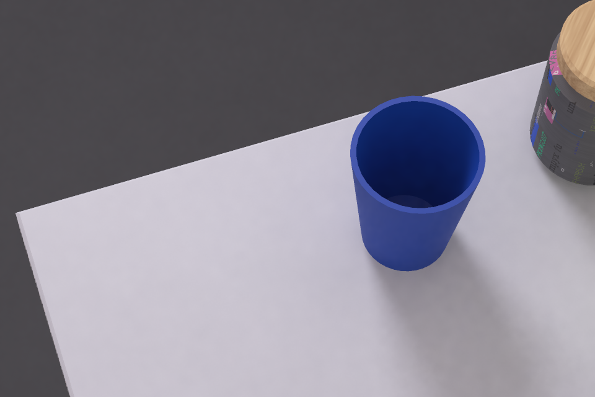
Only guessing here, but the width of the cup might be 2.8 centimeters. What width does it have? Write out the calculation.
Distance ≈ 81.4 cm
Endpoints: (350, 150), (464, 209)
Span in pixels = √((464 - 350)² + (209 - 150)²) = 128 px
Focal length ≈ 1670 px
Physical span = distance · span in pixels / focal length = 81.4 · 128 / 1670 = 6.2 cm
